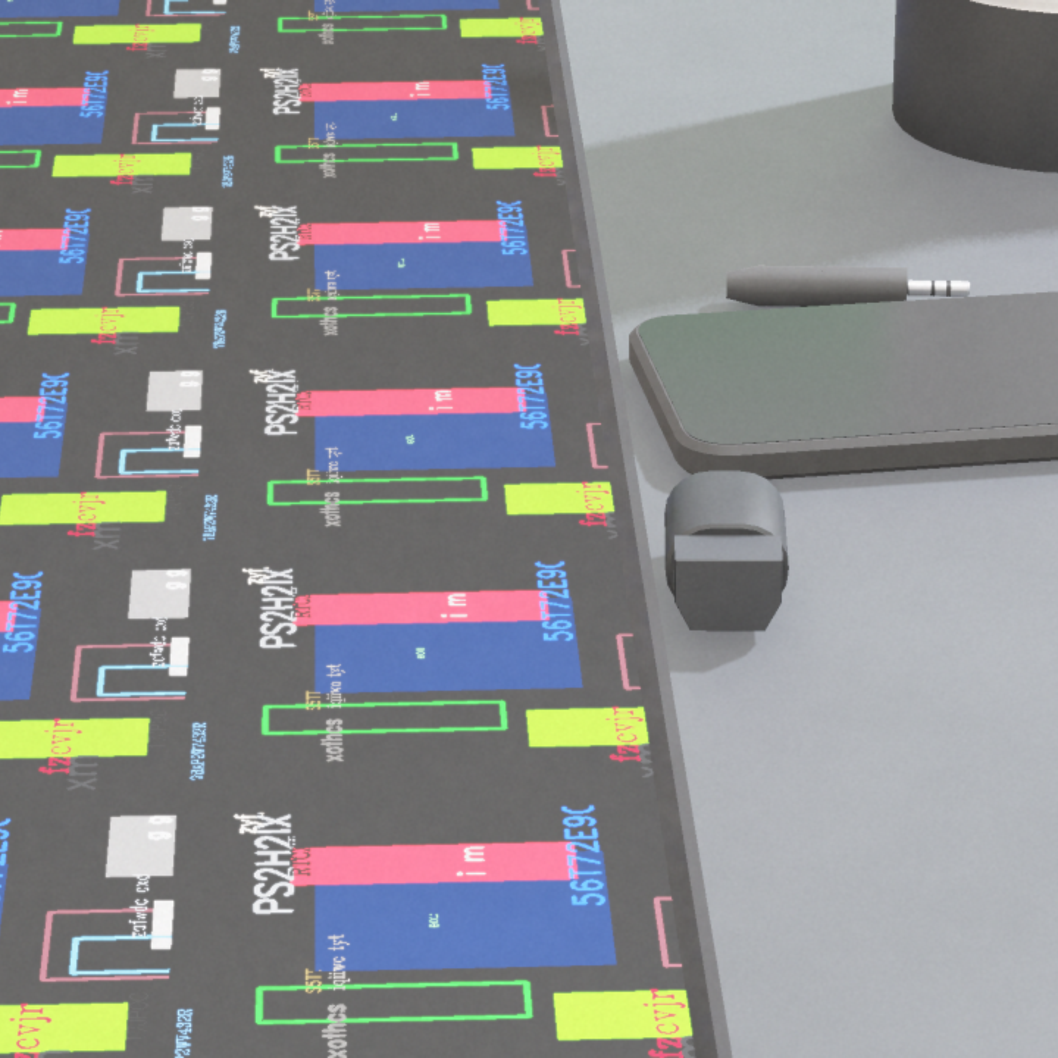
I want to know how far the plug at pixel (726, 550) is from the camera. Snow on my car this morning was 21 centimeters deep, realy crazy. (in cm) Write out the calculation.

Physical span ~ 2.3 cm
Opposite edges: (666, 551), (786, 551)
Span in the image = 786 - 666 = 120 px
Focal length ~ 4480 px
Distance = focal length * physical span / span in the image = 4480 * 2.3 / 120 = 85.9 cm
